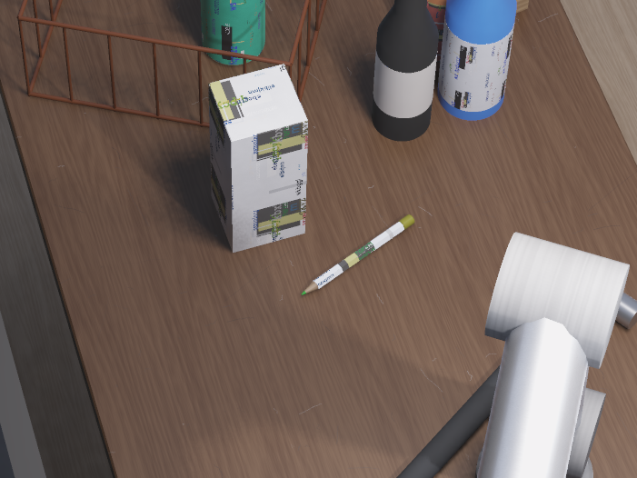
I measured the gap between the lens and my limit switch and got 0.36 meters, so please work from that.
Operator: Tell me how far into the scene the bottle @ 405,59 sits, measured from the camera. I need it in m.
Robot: 2.36 meters
